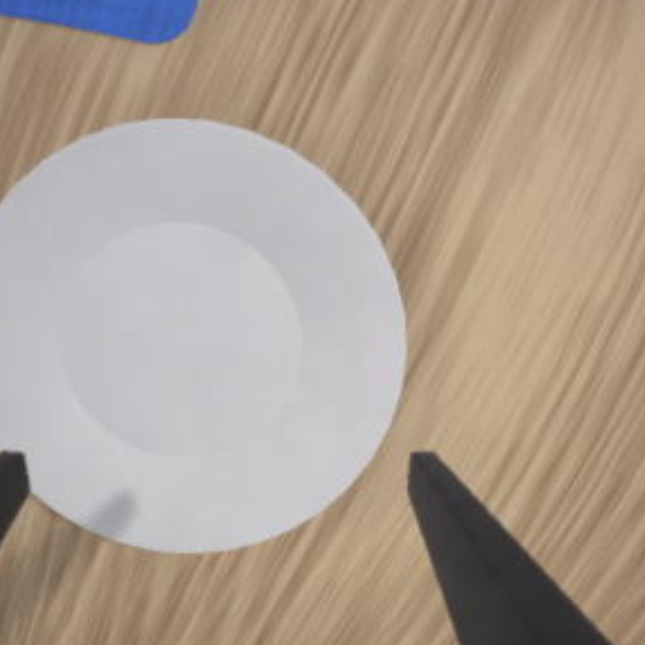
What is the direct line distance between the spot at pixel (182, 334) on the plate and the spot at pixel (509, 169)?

14.1 cm.

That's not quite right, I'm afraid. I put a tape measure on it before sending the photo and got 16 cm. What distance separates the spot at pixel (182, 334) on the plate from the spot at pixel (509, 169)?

16 cm.

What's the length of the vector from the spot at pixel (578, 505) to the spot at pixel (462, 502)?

25.7 cm.

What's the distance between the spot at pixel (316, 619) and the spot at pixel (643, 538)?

20.2 cm.

